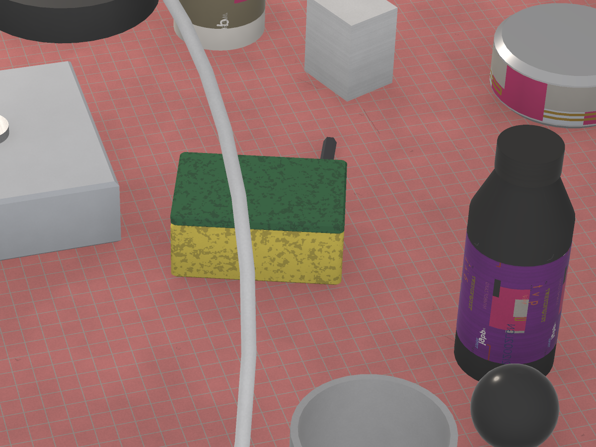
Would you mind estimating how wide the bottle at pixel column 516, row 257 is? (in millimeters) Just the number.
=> 47
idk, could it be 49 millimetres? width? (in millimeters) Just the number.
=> 47
